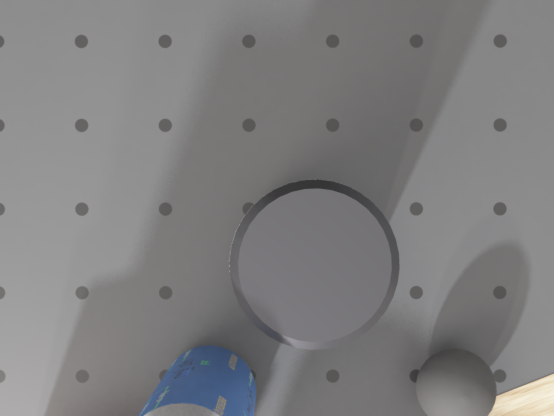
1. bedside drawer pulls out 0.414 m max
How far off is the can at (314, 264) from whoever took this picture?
0.329 m.
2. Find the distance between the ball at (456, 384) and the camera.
0.398 m.
